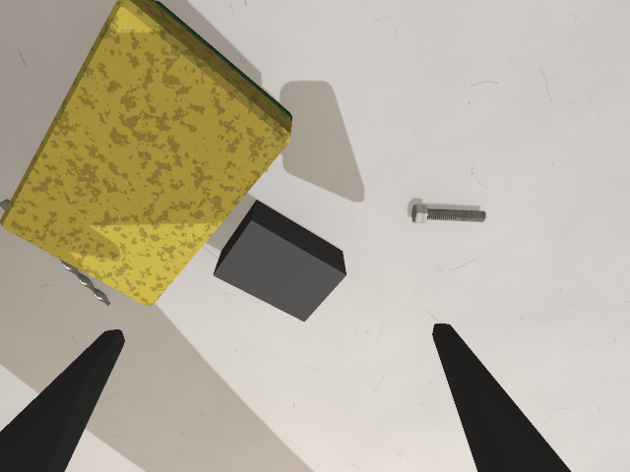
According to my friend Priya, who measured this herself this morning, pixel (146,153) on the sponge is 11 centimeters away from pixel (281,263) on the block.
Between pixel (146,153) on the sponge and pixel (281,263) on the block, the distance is 11 centimeters.
